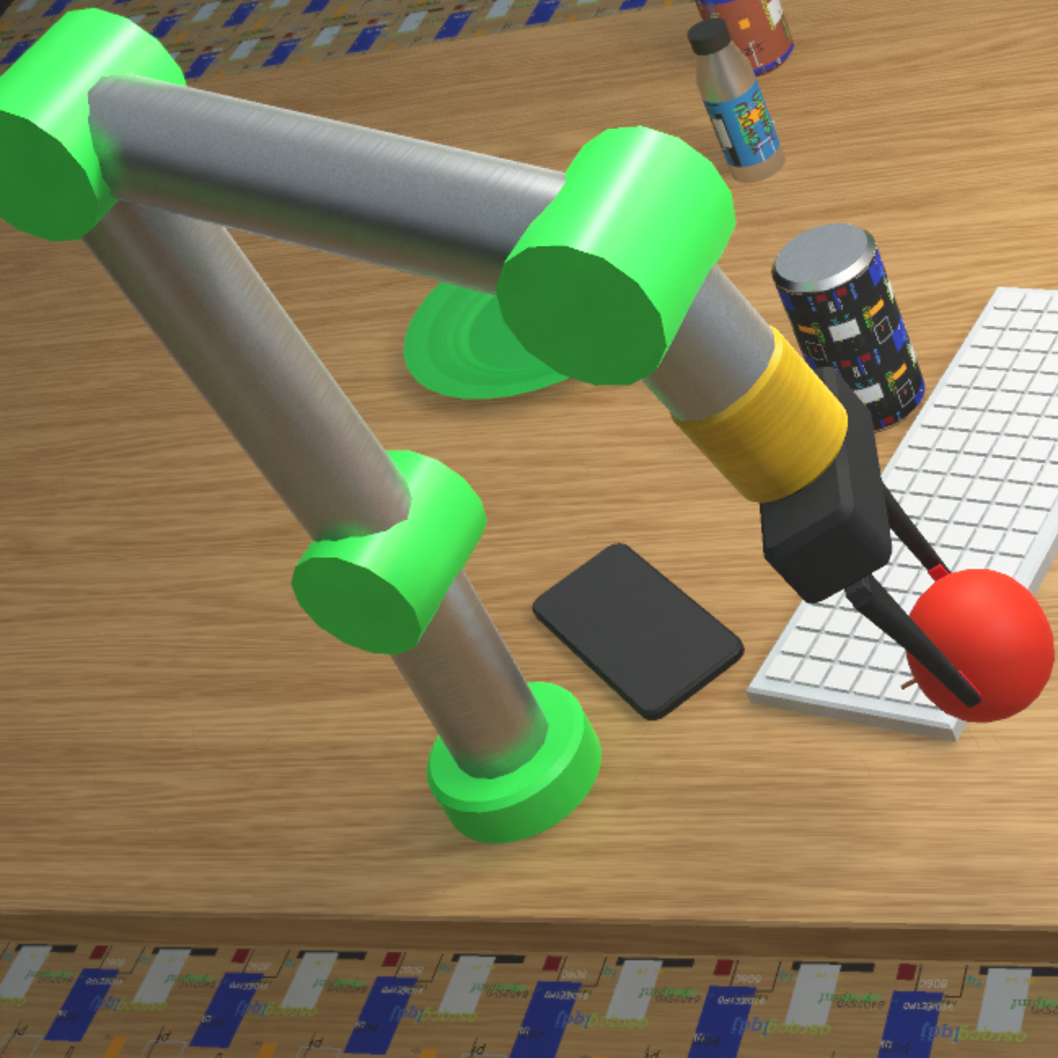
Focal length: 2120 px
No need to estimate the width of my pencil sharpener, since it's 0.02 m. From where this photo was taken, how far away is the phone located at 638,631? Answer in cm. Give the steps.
Actual size ≈ 7.2 cm
Edges: (597, 672), (677, 587)
Size in the image = sqrt((677 - 597)^2 + (672 - 587)^2) = 117 px
Depth = focal length * actual size / size in the image = 2120 * 7.2 / 117 = 130.5 cm
